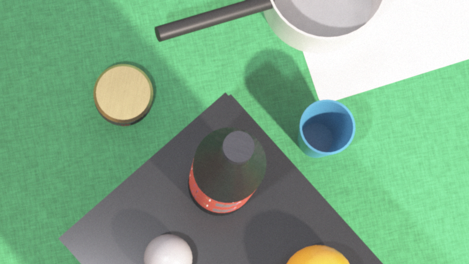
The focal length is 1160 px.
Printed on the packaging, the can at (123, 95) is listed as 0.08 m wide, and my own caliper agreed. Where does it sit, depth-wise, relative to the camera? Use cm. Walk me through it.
Real size ≈ 8.0 cm (given)
Edges: (93, 95), (152, 95)
Apparent size = 152 − 93 = 59 px
Distance from the camera = focal length × real size ÷ apparent size = 1160 × 8.0 ÷ 59 = 157.3 cm
